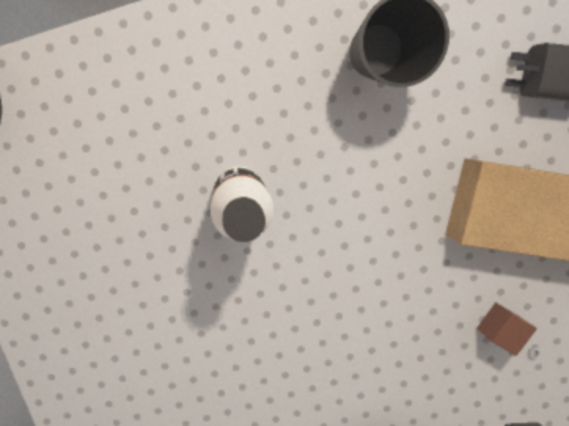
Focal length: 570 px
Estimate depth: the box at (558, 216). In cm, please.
51.7 cm.
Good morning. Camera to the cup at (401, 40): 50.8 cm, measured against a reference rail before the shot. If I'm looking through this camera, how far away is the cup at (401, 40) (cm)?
50.8 cm.
